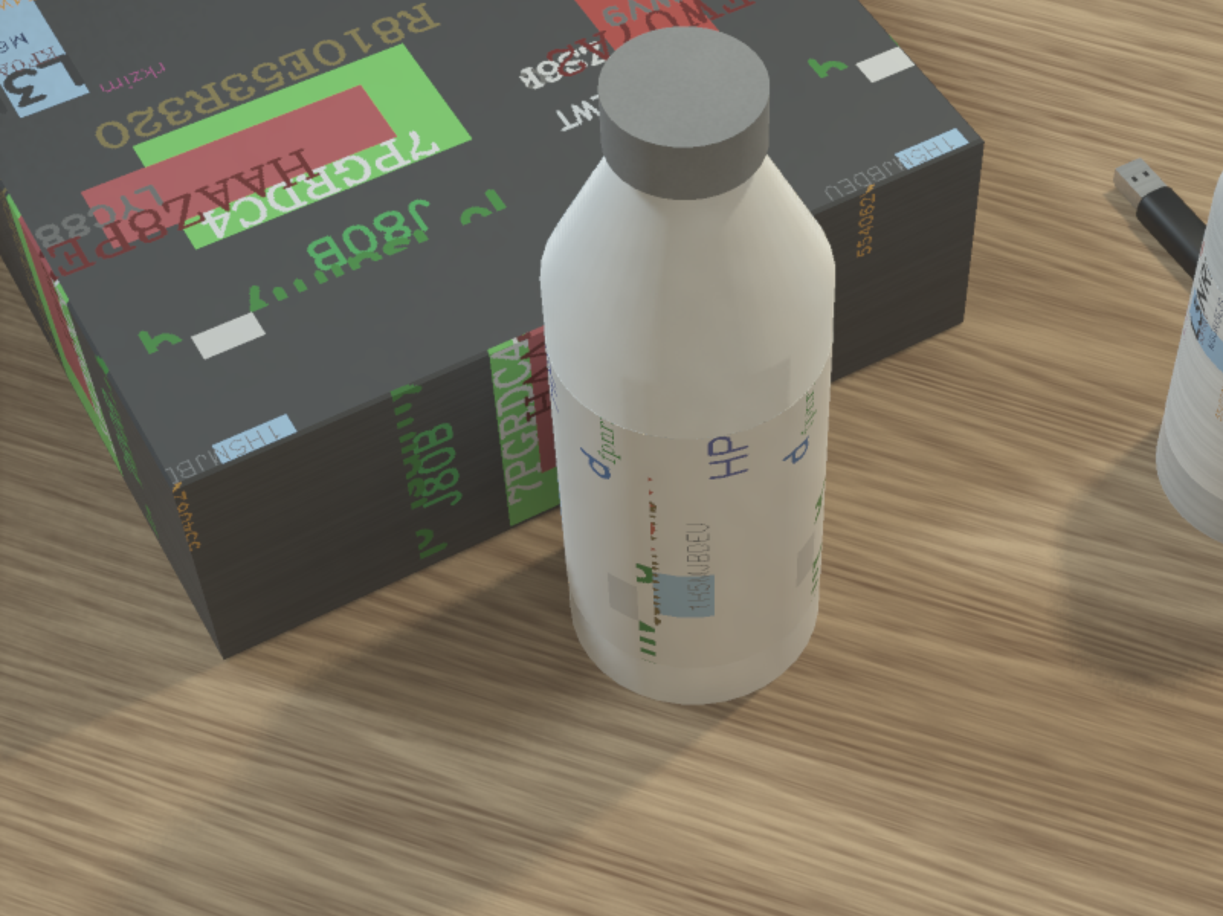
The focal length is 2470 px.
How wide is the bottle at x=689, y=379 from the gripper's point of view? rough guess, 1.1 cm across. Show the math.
Distance ~ 47.4 cm
Endpoints: (547, 364), (831, 364)
Size in the image = 831 - 547 = 284 px
True size = distance * size in the image / focal length = 47.4 * 284 / 2470 = 5.5 cm
